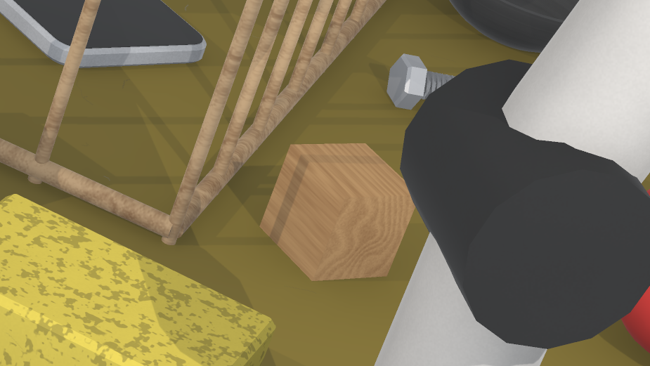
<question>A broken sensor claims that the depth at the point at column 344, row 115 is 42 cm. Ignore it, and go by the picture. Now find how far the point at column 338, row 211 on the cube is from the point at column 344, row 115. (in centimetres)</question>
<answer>Estimated: 14 cm.</answer>
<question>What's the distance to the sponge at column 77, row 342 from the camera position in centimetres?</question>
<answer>Estimated at 60 cm.</answer>
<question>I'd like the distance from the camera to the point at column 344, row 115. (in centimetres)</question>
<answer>Maybe 88 cm.</answer>
